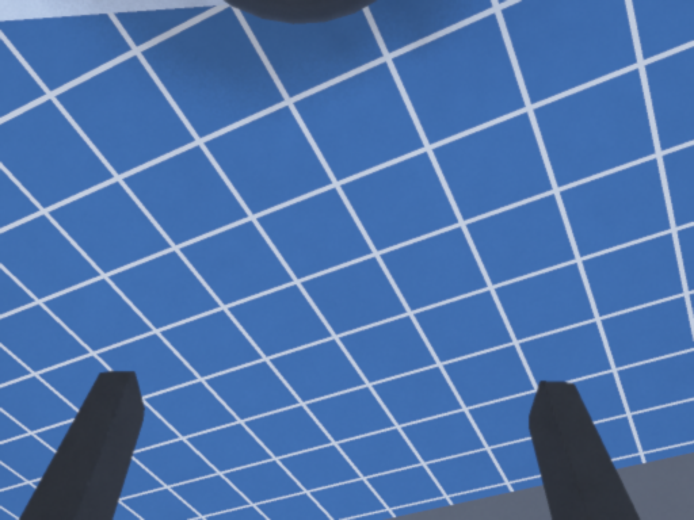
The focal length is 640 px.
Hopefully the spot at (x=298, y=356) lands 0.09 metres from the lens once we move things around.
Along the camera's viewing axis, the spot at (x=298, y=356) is 0.283 metres out.
